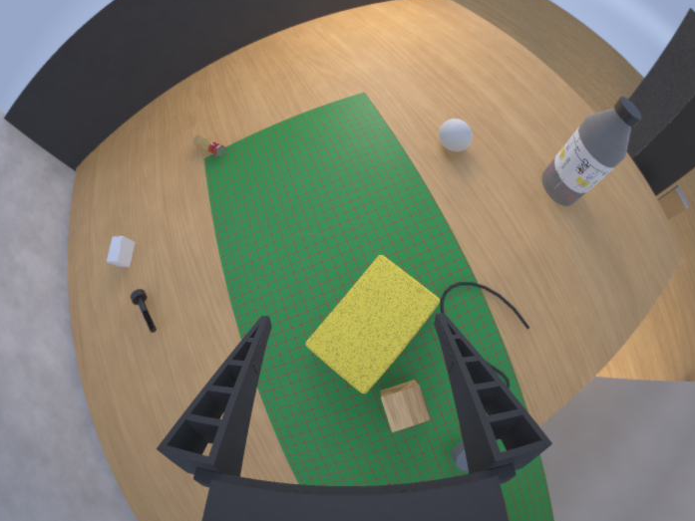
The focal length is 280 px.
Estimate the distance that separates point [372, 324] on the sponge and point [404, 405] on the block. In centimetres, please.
8.1 centimetres
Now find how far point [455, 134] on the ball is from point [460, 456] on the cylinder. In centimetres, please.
35 centimetres
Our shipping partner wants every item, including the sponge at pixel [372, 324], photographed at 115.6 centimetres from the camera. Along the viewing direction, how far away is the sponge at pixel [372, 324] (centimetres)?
24.2 centimetres
